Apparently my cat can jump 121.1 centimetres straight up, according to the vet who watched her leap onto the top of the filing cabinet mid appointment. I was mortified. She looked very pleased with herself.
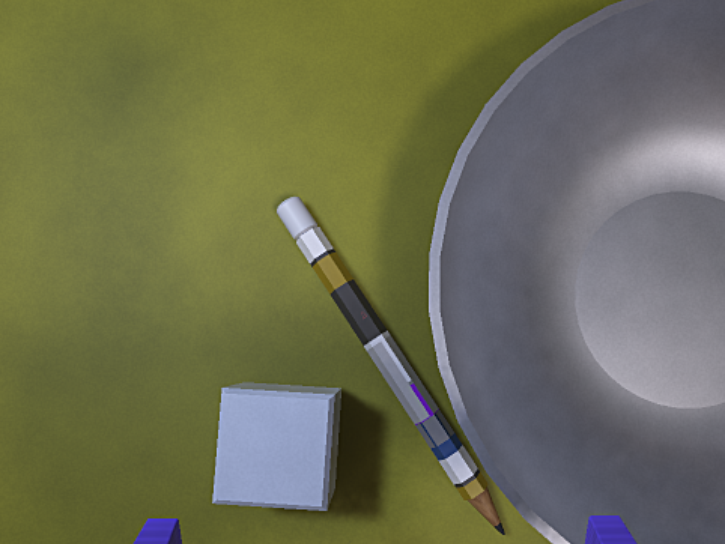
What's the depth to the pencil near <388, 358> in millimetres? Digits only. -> 208
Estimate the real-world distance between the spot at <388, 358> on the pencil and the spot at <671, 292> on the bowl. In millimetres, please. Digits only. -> 97
